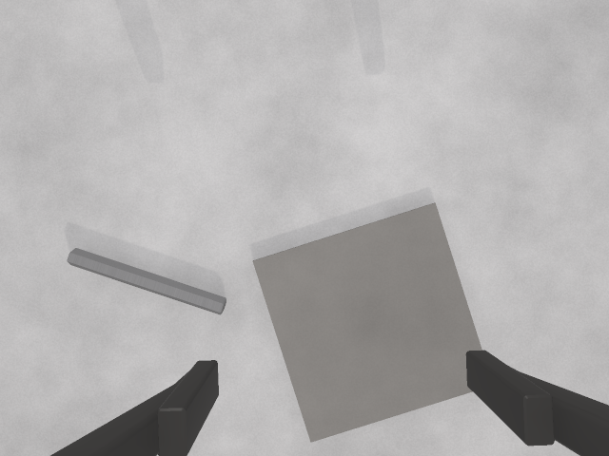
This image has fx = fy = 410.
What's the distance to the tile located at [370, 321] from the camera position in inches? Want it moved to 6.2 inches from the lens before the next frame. 7.6 inches
